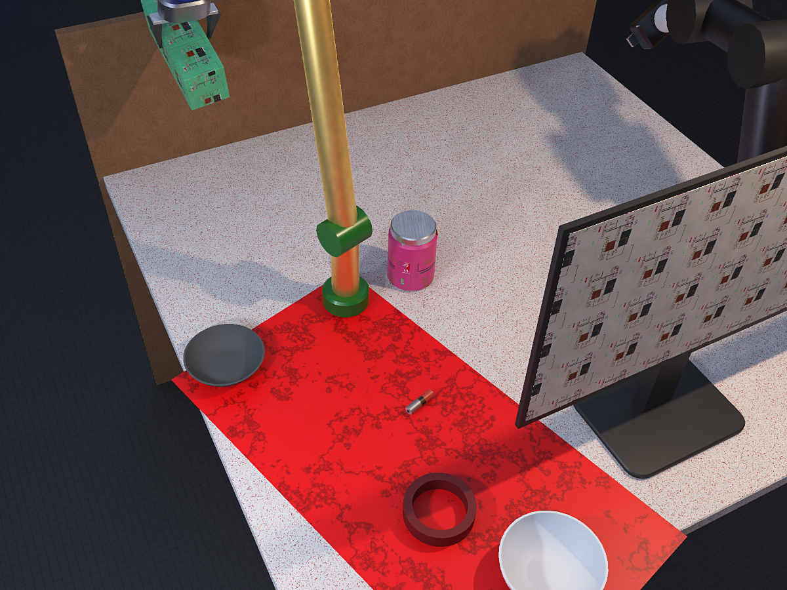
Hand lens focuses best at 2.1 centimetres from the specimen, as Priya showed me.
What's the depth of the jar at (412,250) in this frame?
138.3 centimetres
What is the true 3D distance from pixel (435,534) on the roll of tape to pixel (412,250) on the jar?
47.2 centimetres
